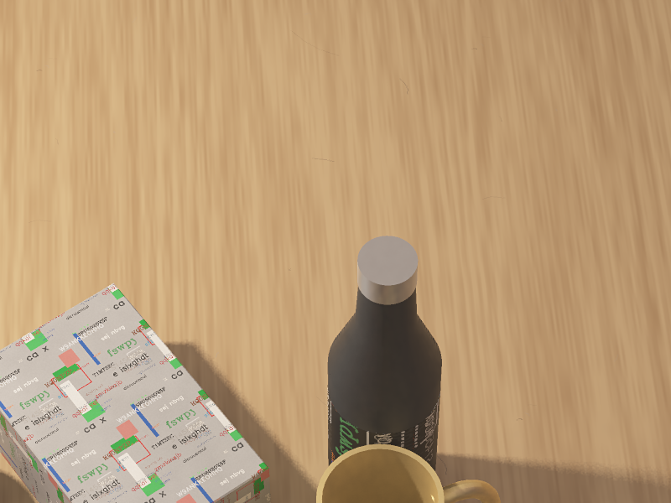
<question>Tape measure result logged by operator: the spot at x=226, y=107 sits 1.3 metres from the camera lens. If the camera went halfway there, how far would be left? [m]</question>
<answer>0.65 metres</answer>
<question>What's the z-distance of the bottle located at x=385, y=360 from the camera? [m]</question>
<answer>approximately 1.05 metres</answer>
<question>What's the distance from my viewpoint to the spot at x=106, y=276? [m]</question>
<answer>approximately 1.24 metres</answer>
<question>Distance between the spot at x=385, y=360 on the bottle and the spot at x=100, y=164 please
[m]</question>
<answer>approximately 0.28 metres</answer>
